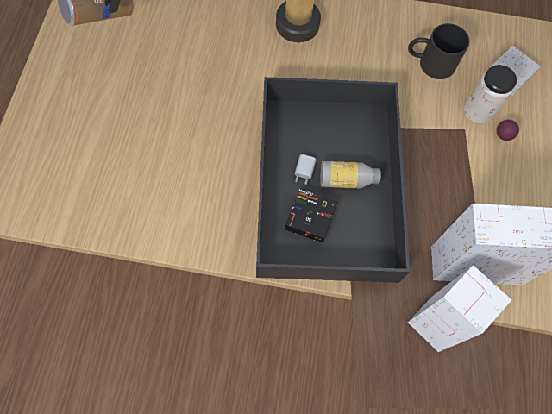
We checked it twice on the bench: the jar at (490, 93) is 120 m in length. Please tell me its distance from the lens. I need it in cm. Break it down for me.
120 m can't be right, so I'll go by the picture.
Physical span ≈ 12.4 cm
Endpoints: (473, 120), (508, 67)
Span in the image = sqrt((508 - 473)^2 + (120 - 67)^2) = 64 px
Focal length ≈ 550 px
Distance from the camera = focal length * physical span / span in the image = 550 * 12.4 / 64 = 106.6 cm
